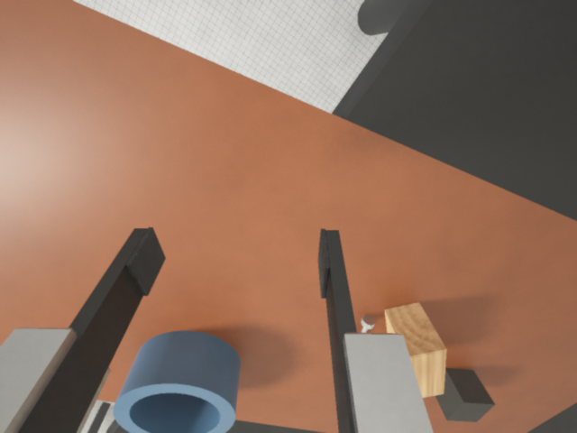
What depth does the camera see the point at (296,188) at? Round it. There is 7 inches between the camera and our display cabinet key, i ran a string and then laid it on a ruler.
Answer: 7 inches
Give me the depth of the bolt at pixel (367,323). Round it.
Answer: 10 inches
